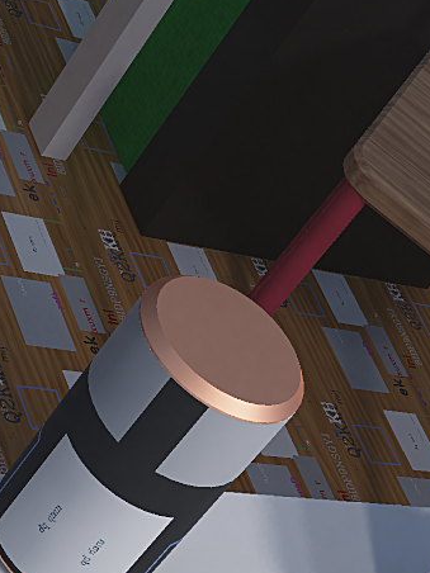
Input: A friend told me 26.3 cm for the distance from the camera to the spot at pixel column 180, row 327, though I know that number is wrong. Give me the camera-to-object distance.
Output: ~57.7 cm.
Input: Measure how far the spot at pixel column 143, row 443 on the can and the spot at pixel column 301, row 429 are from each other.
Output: ~158.9 cm.
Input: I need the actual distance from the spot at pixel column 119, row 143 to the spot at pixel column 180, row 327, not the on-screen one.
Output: ~179.9 cm.
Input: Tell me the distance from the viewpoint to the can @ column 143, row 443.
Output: ~57.7 cm.
